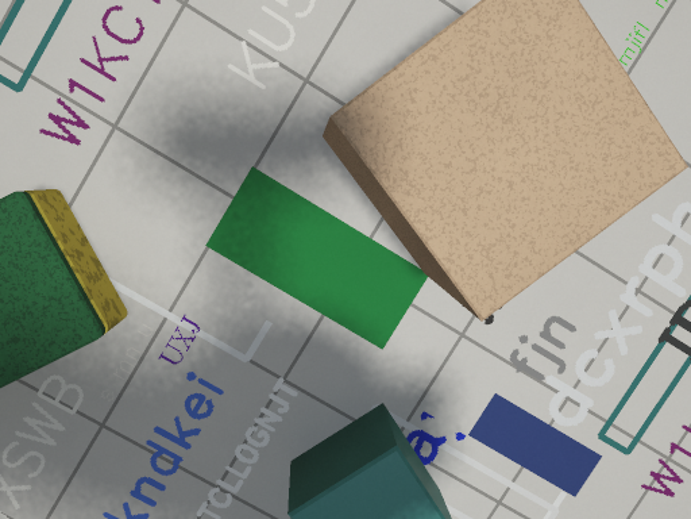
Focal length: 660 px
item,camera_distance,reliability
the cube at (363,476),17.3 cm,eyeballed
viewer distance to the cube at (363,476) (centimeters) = 24
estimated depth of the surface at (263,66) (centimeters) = 26.6
